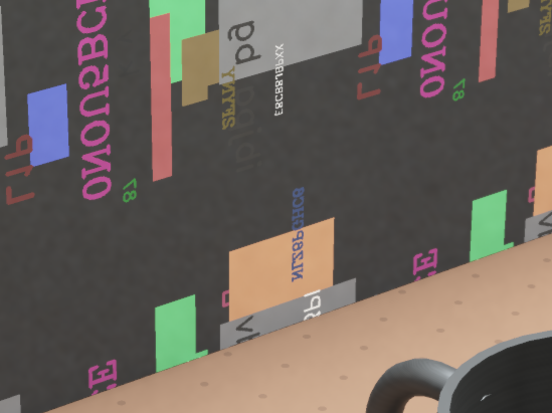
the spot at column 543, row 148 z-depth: 83.9 cm.
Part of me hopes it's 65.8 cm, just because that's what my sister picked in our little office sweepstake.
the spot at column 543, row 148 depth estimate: 83.9 cm.
